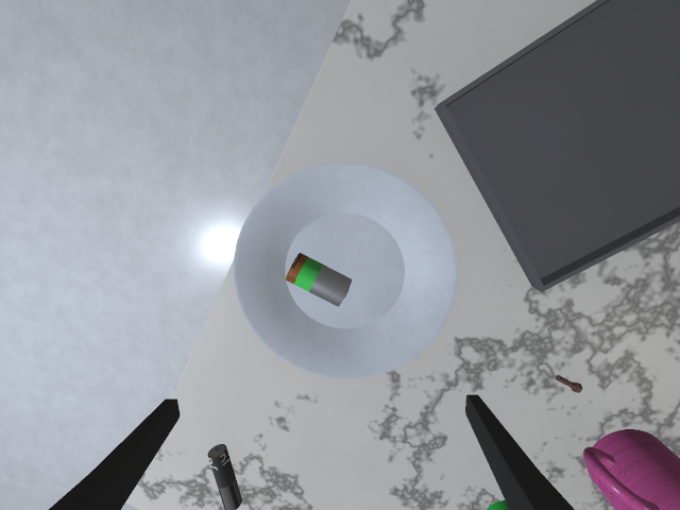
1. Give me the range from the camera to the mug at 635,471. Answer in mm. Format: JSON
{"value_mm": 272}
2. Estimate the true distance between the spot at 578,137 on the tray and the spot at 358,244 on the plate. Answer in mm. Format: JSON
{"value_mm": 189}
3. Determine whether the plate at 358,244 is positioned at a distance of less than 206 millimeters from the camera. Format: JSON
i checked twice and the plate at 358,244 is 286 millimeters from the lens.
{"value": false}
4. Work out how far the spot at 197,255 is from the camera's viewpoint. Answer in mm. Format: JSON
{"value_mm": 1158}
